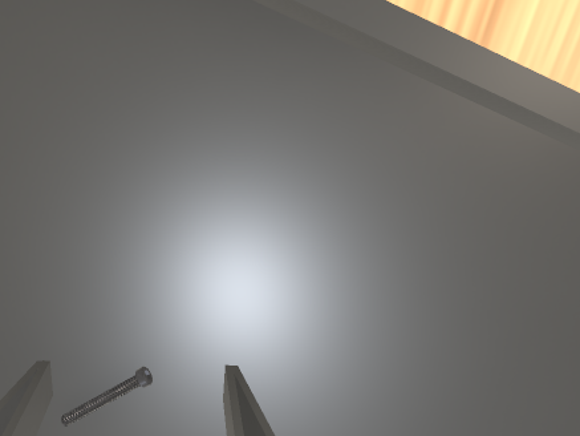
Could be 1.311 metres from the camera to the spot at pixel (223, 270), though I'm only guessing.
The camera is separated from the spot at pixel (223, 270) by 0.097 metres.
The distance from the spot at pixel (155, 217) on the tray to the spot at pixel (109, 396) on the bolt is 0.046 metres.
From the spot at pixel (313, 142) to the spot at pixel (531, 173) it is 0.046 metres.
